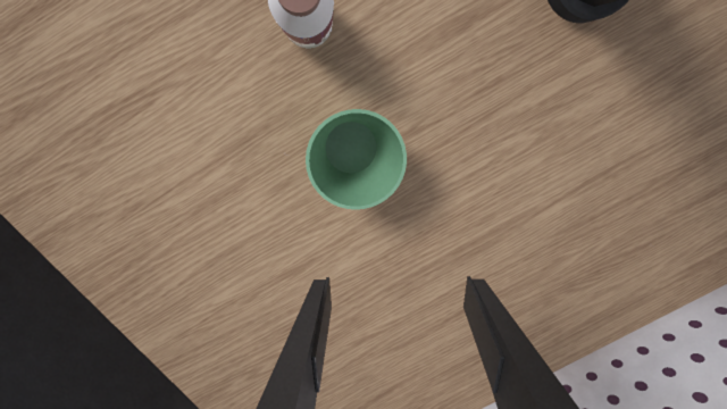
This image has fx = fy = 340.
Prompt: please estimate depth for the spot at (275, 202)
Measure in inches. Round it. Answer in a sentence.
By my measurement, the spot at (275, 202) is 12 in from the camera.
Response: The camera sees the spot at (275, 202) at a depth of 12 in.

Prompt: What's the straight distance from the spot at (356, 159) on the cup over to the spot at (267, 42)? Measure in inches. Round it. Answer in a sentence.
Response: In the real scene, the spot at (356, 159) on the cup and the spot at (267, 42) are separated by 4 in, point to point.

